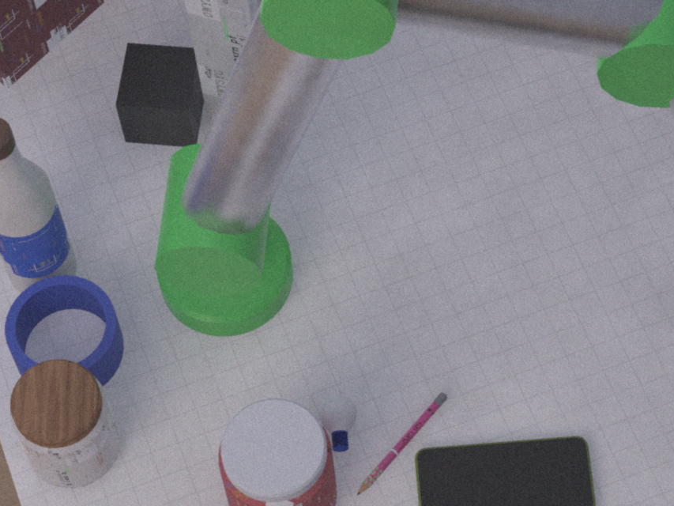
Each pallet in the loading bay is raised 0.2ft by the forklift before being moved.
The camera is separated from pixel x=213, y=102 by 6.1ft.
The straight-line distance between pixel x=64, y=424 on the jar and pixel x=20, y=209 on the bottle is 0.6ft.
